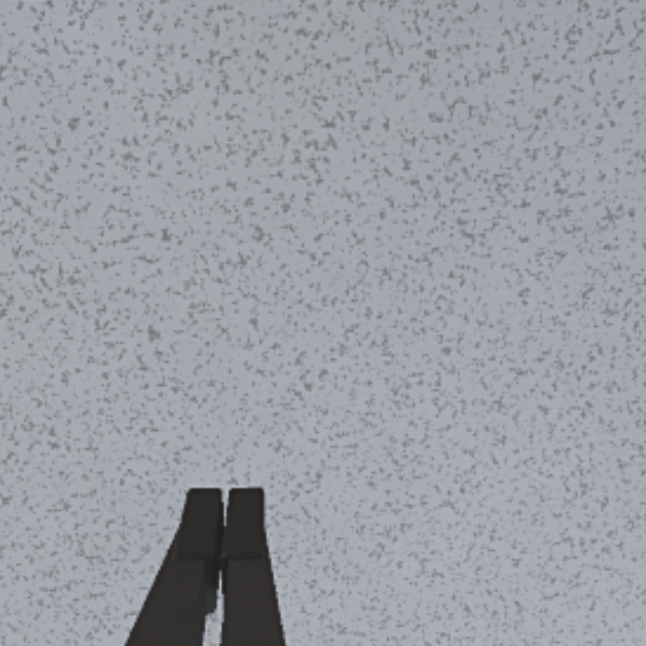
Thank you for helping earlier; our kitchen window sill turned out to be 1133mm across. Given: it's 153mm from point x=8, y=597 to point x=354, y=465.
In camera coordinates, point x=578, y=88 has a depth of 225mm.
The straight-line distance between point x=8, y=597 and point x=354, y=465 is 153mm.
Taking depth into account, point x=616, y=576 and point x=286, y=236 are 200mm apart.
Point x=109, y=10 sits 205mm from the camera.
